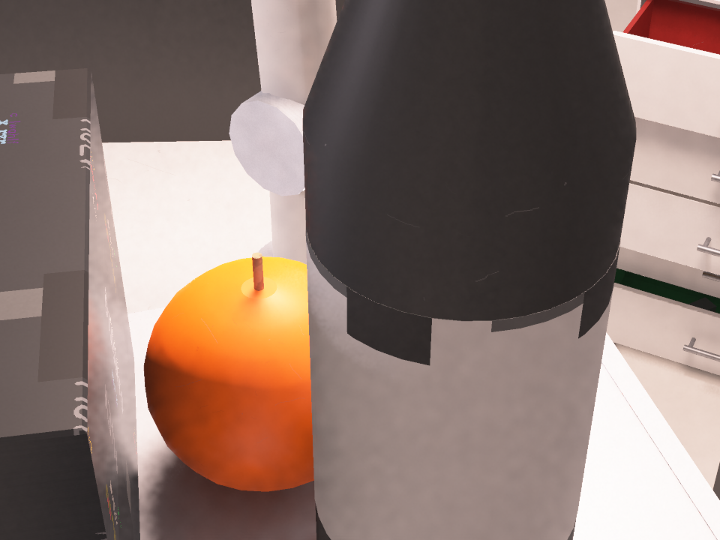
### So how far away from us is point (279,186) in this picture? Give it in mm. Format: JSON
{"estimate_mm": 807}

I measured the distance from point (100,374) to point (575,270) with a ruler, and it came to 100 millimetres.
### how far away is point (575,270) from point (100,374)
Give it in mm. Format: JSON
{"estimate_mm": 100}

